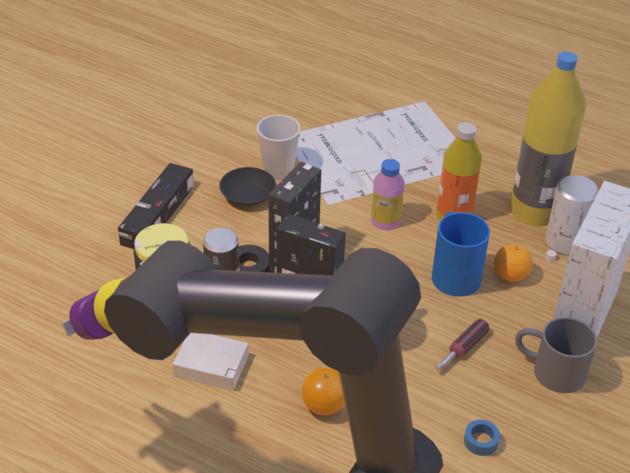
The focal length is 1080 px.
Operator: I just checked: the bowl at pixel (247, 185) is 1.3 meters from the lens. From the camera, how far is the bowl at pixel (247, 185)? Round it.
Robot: 1.3 meters
